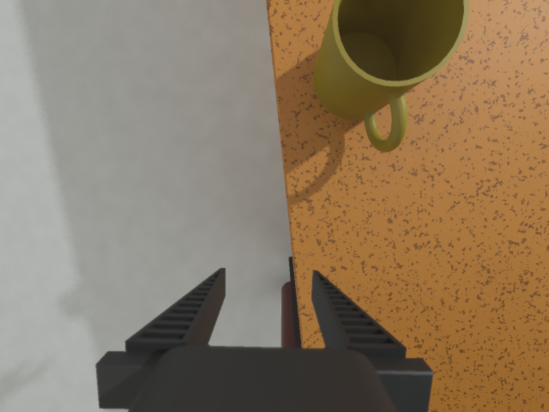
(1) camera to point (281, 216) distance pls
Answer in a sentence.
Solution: Measured from the camera, point (281, 216) is 1.002 m away.
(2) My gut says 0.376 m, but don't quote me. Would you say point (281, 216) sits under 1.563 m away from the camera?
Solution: yes
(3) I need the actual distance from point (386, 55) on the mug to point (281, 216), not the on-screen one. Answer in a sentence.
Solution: The straight-line distance between point (386, 55) on the mug and point (281, 216) is 0.806 m.
